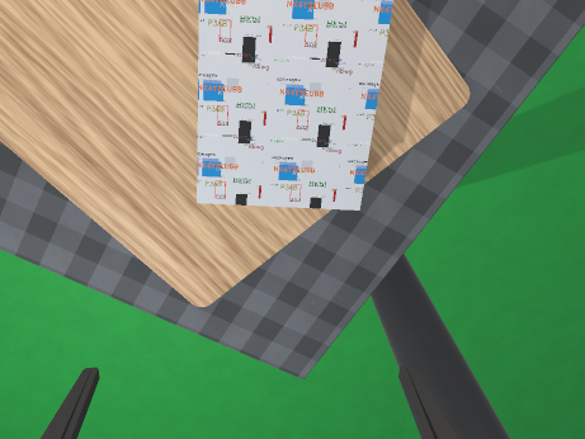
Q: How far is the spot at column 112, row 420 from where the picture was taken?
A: 1.511 m.
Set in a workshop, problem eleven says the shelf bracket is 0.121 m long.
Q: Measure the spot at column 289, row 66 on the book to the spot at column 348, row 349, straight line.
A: 1.241 m.
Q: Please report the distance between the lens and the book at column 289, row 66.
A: 0.322 m.
